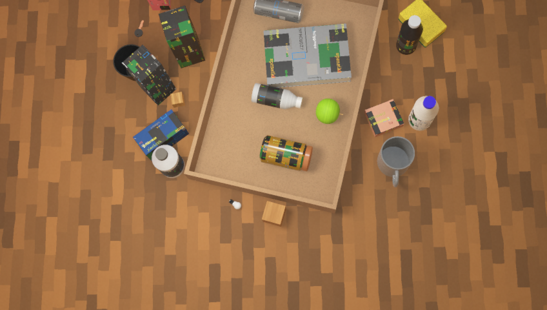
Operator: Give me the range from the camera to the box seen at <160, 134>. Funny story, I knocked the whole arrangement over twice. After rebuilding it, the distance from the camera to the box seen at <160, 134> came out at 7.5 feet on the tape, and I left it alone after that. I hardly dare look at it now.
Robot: 7.5 feet
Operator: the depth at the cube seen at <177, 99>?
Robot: 7.7 feet
